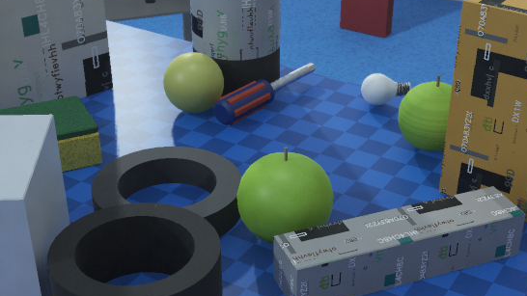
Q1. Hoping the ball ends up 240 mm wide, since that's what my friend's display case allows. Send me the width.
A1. 55 mm

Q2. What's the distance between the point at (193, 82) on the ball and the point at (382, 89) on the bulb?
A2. 181 mm

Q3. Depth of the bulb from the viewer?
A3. 816 mm

